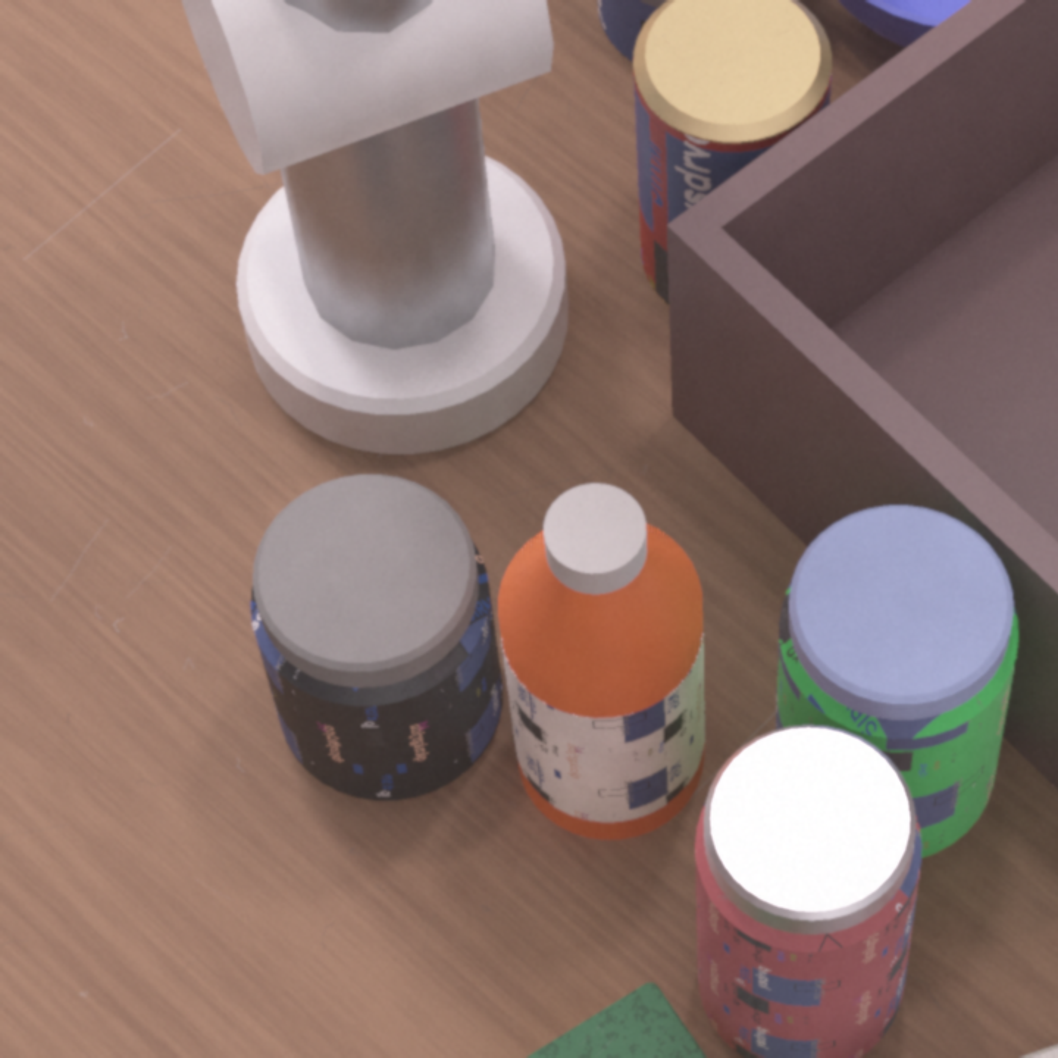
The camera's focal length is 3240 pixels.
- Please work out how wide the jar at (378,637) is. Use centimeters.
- The jar at (378,637): about 7.3 cm.
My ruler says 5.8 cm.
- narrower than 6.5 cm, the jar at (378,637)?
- yes
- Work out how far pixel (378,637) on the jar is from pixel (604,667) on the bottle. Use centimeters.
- I get 6 cm.
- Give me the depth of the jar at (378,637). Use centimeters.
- Depth: 79.3 cm.
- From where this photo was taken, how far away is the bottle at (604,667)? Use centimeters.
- 77.1 cm.
